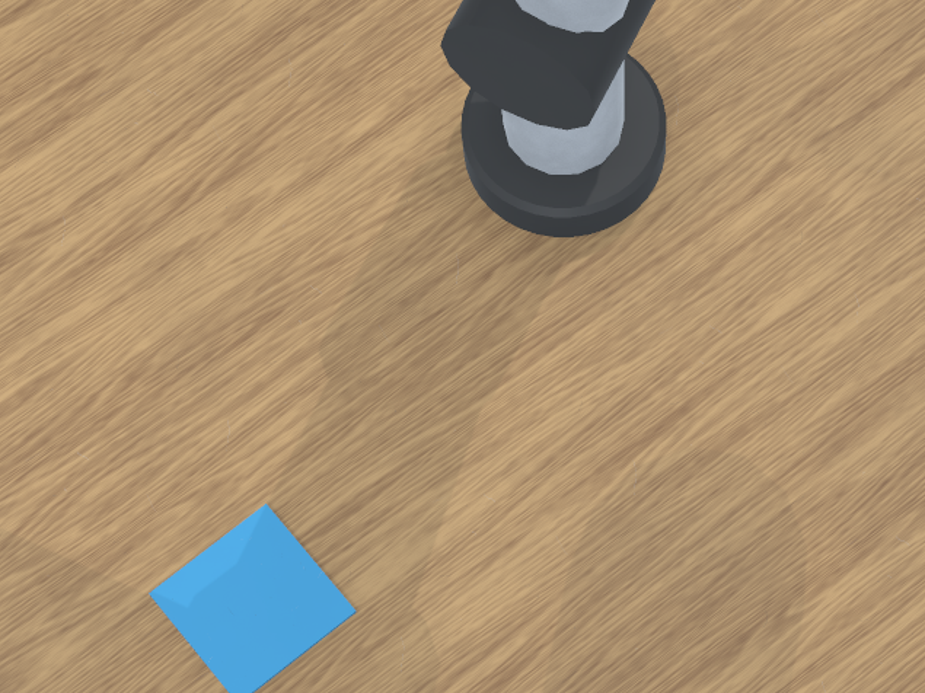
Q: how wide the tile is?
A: 0.08 m.
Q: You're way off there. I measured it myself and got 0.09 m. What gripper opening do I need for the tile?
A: 0.09 m.
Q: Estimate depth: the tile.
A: 1.65 m.
